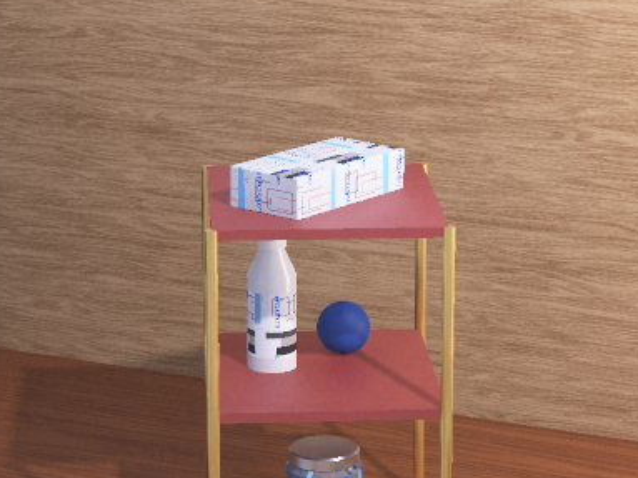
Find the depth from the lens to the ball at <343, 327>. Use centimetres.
Somewhere near 253 cm.
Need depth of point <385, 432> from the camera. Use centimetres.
291 cm.
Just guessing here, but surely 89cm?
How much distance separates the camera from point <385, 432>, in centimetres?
Somewhere near 291 cm.
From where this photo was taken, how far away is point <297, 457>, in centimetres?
247 cm from the camera.
